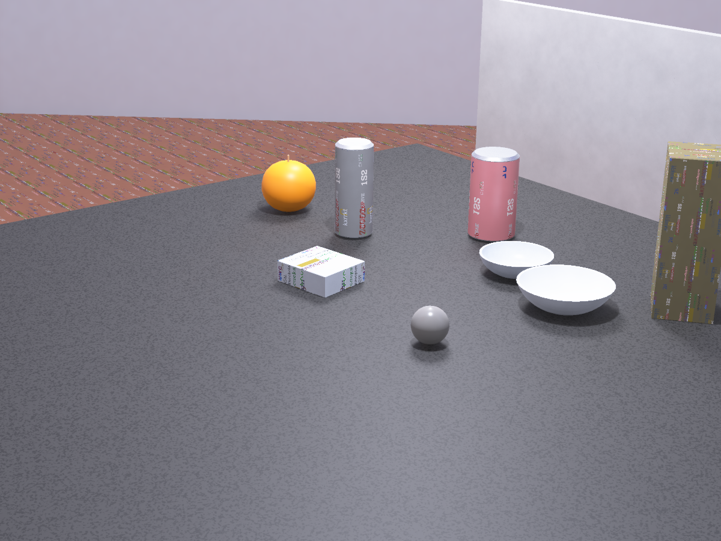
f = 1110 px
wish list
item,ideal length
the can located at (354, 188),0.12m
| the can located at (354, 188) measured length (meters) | 0.14 |
